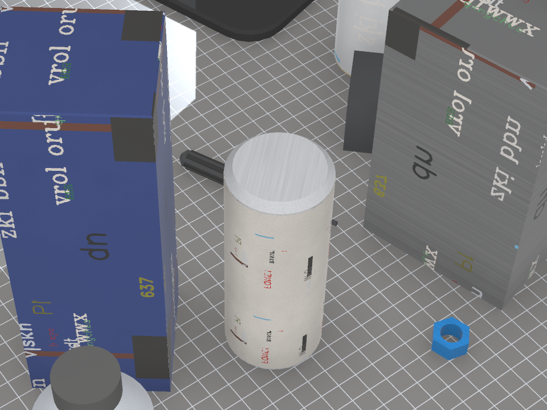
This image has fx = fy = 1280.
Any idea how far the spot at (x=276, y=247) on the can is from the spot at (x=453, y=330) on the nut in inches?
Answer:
5.7 inches
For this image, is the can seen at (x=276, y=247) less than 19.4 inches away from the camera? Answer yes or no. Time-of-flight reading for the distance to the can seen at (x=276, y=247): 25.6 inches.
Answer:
no
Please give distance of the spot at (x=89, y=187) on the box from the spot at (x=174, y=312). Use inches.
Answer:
6.2 inches
